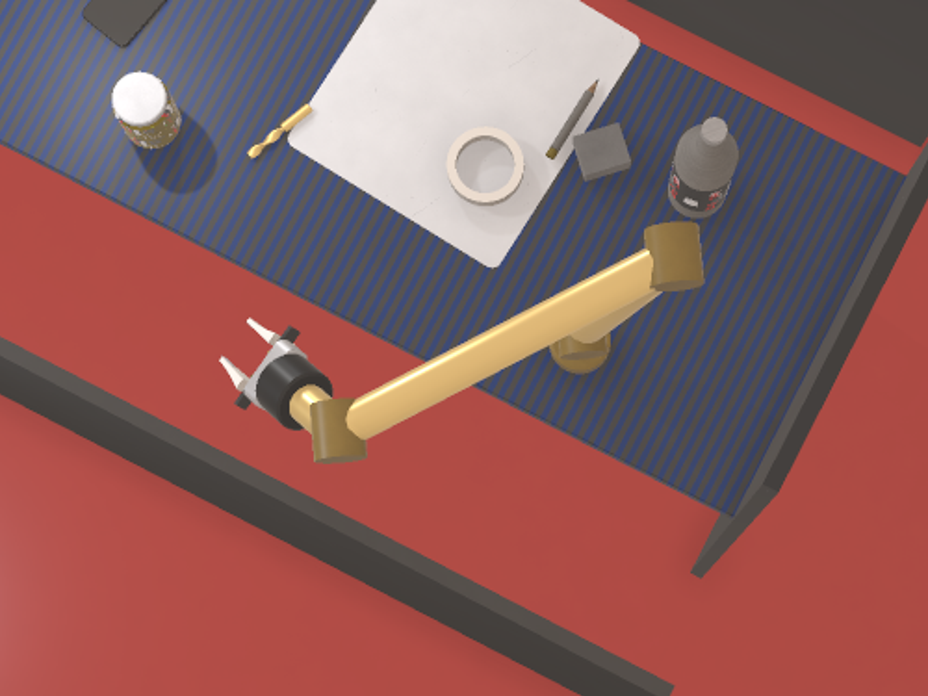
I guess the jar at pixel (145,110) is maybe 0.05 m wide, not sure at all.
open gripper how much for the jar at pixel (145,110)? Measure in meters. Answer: 0.07
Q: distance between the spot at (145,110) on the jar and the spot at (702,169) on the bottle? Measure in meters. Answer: 0.7
